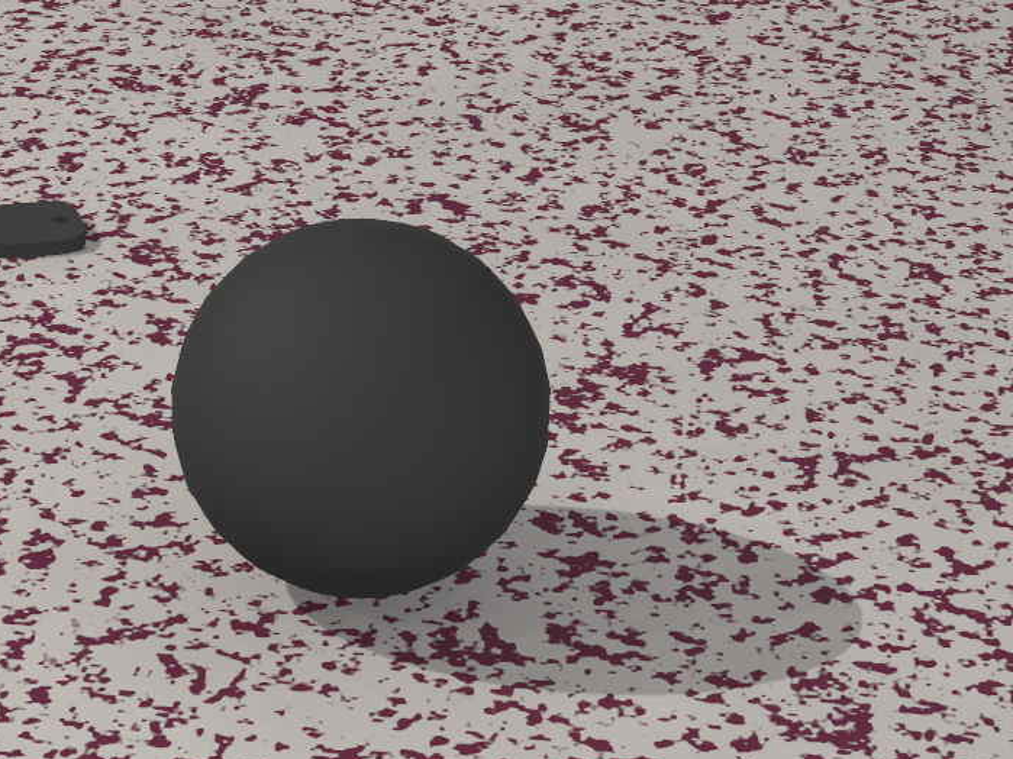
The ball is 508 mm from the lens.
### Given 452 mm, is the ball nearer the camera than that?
no

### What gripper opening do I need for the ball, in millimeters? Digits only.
65

